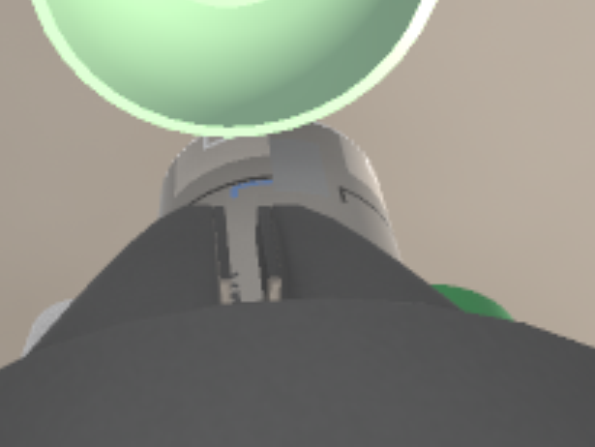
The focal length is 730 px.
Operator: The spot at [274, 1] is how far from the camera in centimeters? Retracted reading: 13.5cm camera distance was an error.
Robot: It's roughly 18cm from the lens.
